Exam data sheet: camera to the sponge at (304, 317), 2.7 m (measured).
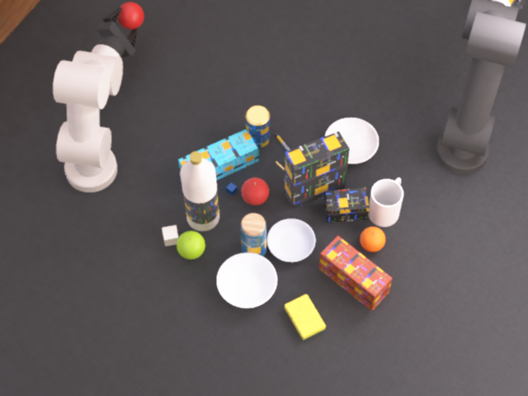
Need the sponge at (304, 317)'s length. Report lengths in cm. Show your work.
Depth = 270.0 cm (your figure)
Opposite edges: (295, 300), (314, 334)
Size in the image = √((314 - 295)² + (334 - 300)²) = 39 px
Focal length ≈ 1050 px
Real size = depth × size in the image / focal length = 270.0 × 39 / 1050 = 10.0 cm
